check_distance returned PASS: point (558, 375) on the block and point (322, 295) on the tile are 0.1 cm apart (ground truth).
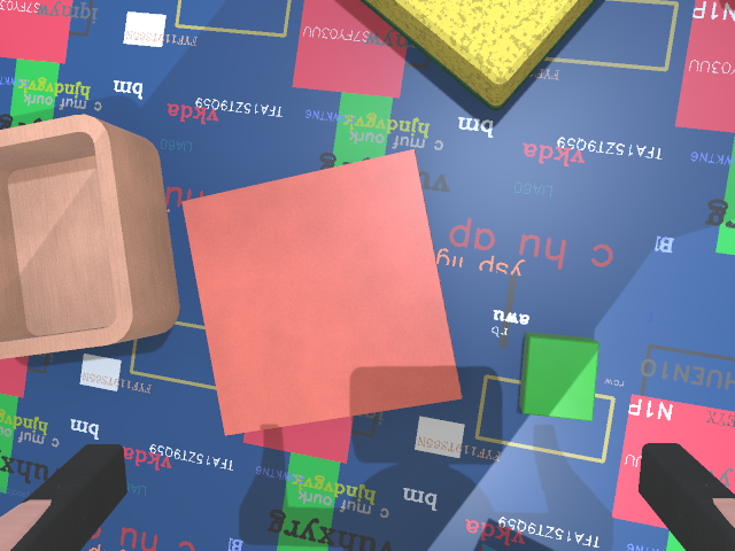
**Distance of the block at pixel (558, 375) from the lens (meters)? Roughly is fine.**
about 0.2 m

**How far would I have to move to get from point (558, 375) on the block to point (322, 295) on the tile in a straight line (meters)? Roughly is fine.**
Roughly 0.1 m. The 0.1 cm figure must have the wrong number or unit.

